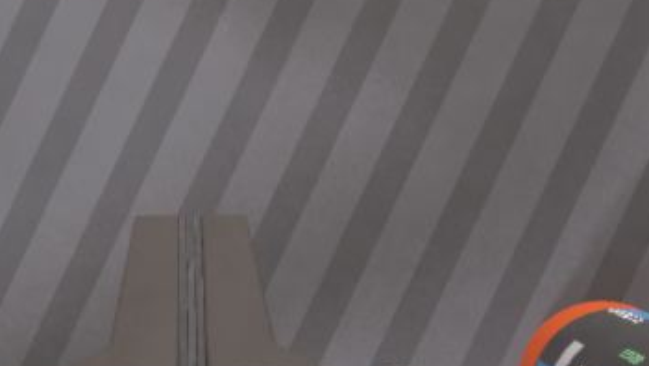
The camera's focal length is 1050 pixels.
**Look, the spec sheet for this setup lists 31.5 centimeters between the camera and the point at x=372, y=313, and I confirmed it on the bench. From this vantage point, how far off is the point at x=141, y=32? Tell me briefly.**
The camera is 30.9 centimeters from the point at x=141, y=32.

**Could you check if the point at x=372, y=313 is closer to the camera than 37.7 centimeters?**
Yes

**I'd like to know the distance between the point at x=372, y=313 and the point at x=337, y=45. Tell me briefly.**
I get 7.9 centimeters.

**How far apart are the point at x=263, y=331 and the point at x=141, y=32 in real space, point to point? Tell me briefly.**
It comes to 20.9 centimeters.

